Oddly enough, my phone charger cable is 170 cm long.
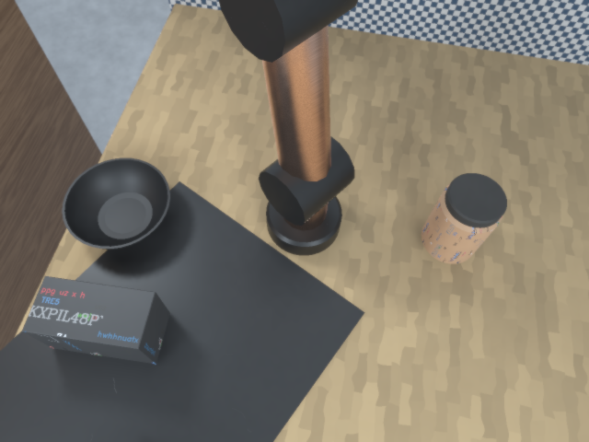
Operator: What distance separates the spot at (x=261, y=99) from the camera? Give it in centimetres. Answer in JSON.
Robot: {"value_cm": 73.6}
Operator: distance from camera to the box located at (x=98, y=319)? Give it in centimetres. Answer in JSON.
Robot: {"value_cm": 48.8}
